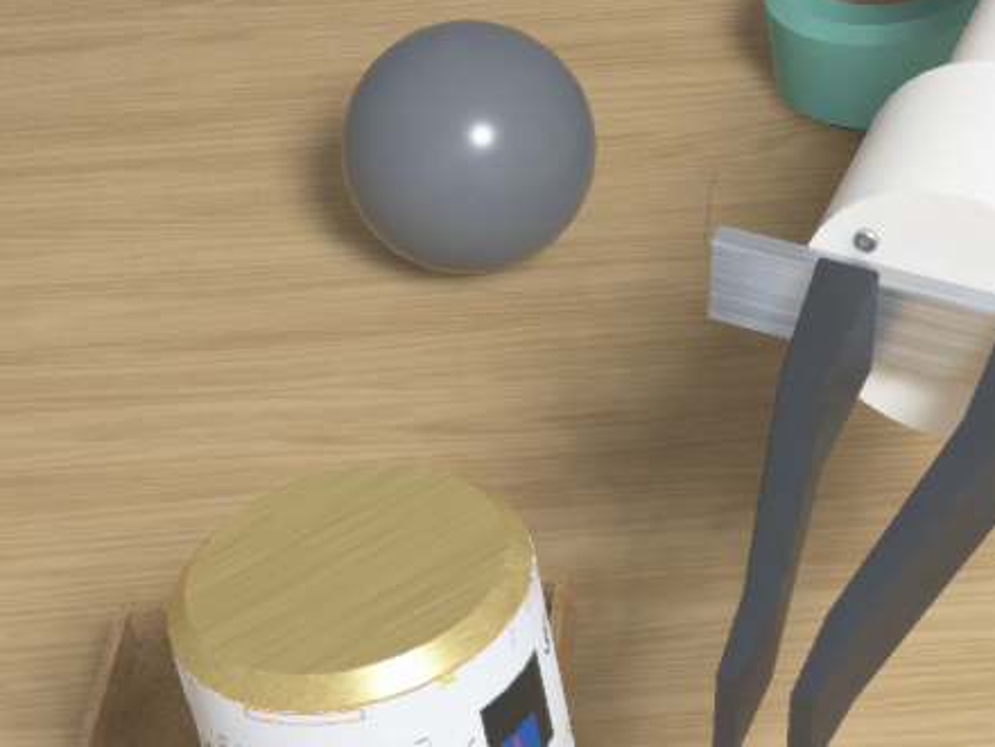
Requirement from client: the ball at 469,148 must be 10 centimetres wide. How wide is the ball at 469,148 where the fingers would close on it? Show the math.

Depth: about 87.0 cm
Opposite edges: (340, 147), (595, 147)
Size in pixels = 595 - 340 = 255 px
Focal length: about 3370 px
Physical size = depth * size in pixels / focal length = 87.0 * 255 / 3370 = 6.6 cm
